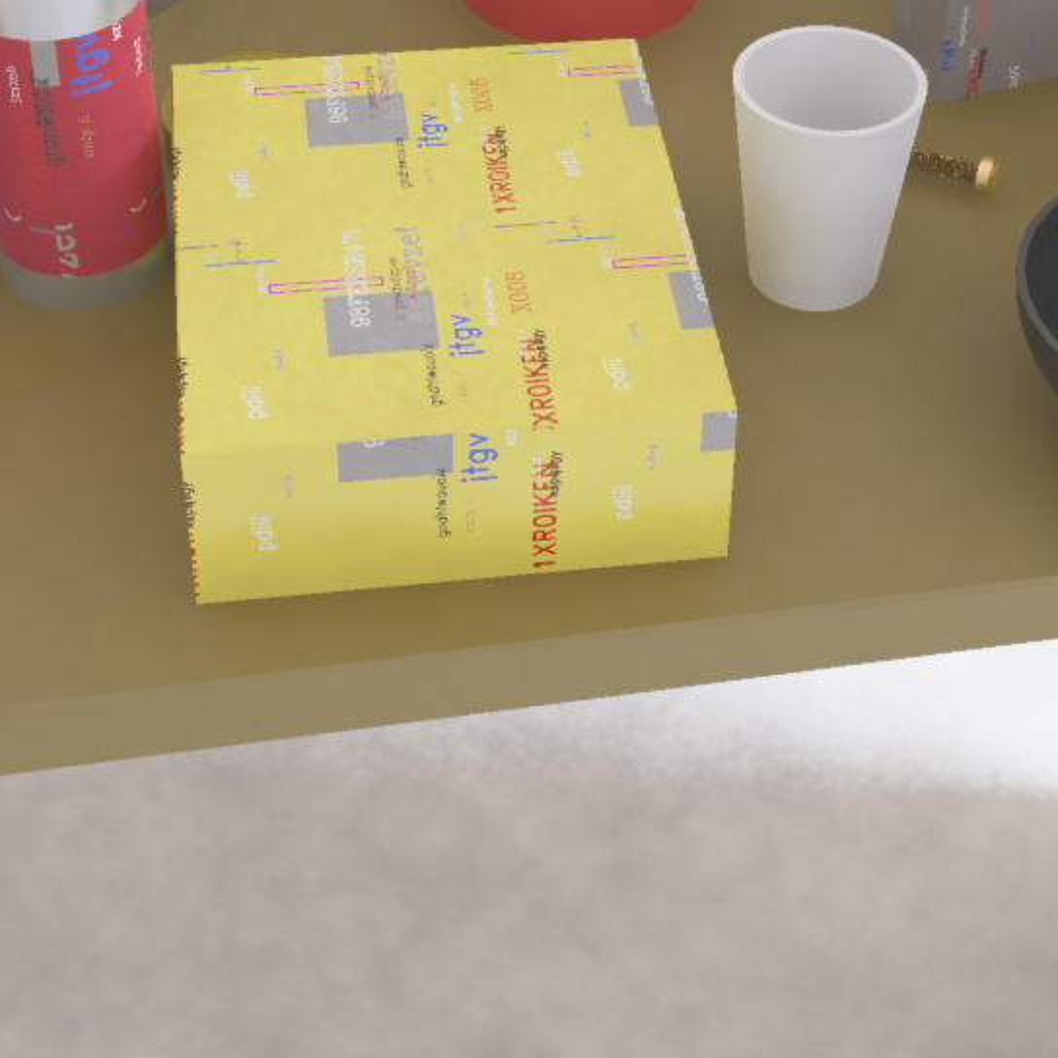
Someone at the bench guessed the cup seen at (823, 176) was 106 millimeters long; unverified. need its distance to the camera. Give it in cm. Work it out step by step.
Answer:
True size ≈ 10.1 cm
Edges: (830, 26), (830, 310)
Apparent size = 310 − 26 = 284 px
Focal length ≈ 2600 px
Depth = focal length × true size / apparent size = 2600 × 10.1 / 284 = 92.5 cm
